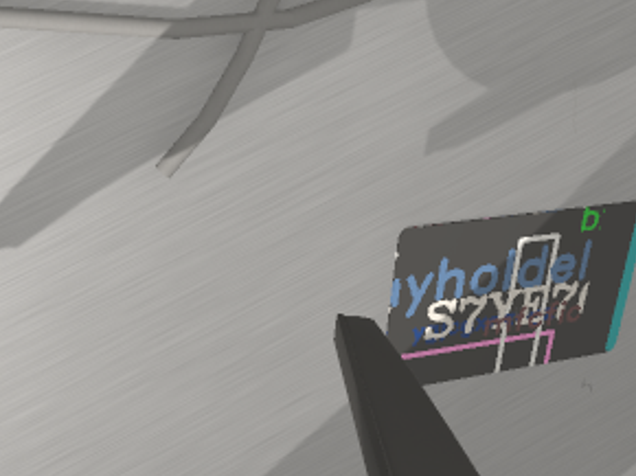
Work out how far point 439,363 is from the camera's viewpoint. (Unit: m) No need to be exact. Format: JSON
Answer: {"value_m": 0.24}
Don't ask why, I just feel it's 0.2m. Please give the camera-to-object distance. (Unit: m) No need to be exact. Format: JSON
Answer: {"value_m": 0.24}
